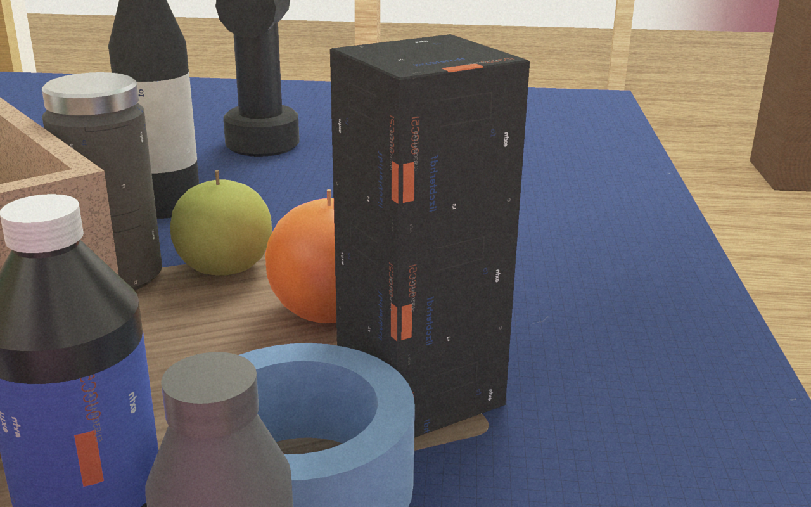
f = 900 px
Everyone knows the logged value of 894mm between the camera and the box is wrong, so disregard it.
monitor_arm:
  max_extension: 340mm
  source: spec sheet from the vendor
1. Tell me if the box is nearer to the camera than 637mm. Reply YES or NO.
YES.
